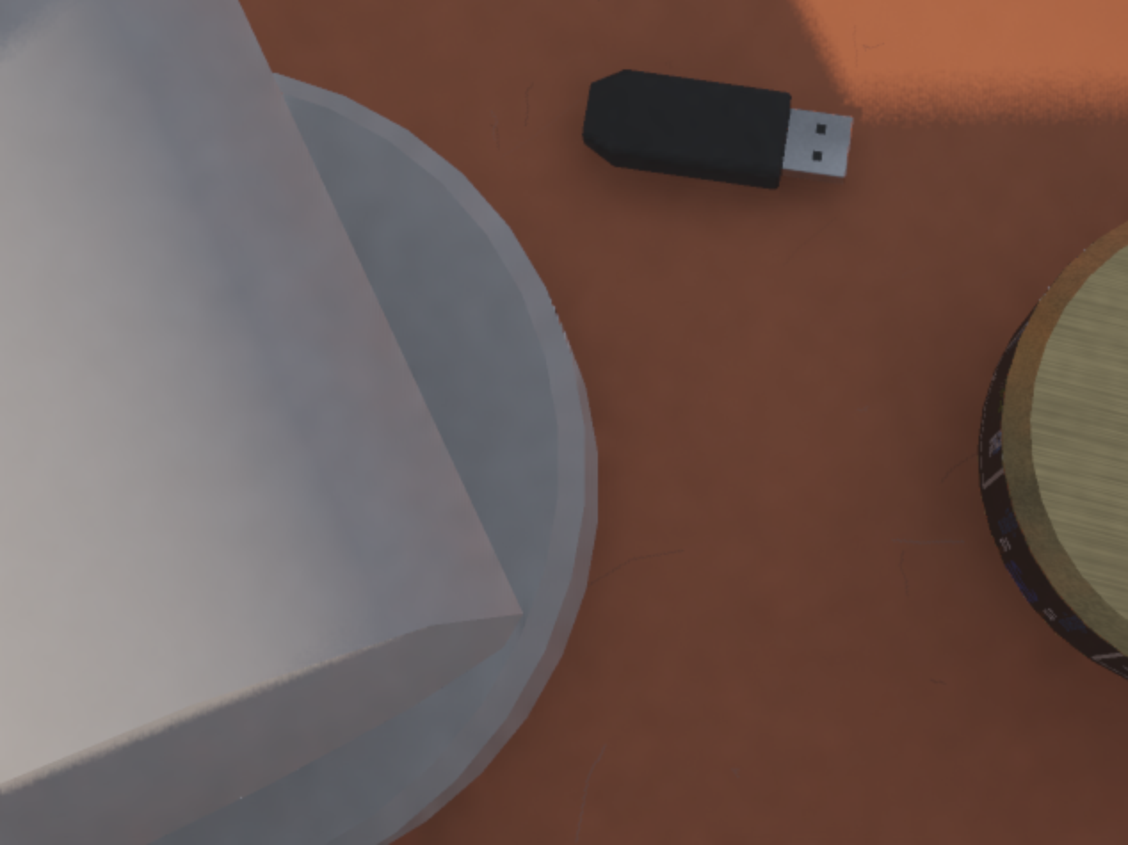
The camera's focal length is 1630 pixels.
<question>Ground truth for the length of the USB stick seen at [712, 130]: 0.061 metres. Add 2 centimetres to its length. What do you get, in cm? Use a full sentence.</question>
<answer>That comes to 8.1 centimetres.</answer>
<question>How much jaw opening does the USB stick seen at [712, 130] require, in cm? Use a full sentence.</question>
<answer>The width across the USB stick seen at [712, 130] works out to 2.3 centimetres.</answer>
